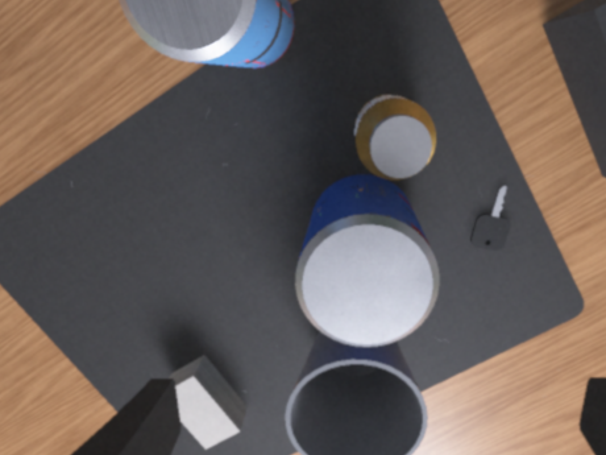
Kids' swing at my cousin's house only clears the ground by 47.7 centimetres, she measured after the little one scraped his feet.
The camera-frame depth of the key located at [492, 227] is 33 centimetres.
